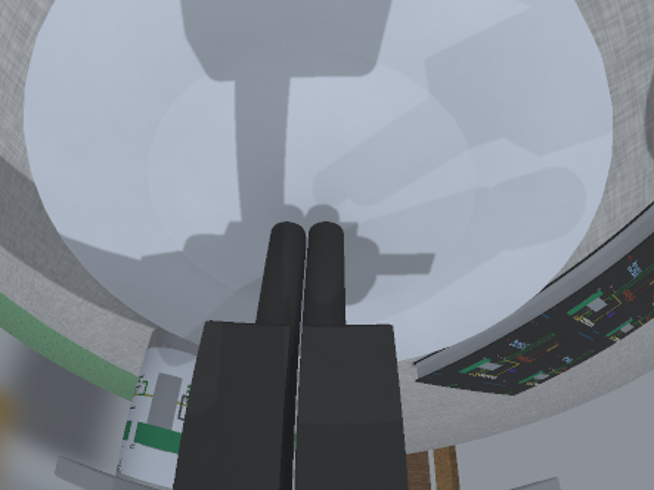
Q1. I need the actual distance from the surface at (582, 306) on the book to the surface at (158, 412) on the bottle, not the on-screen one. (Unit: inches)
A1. 9.6 in.

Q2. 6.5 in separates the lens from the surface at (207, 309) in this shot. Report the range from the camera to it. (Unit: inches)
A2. 6.5 in.

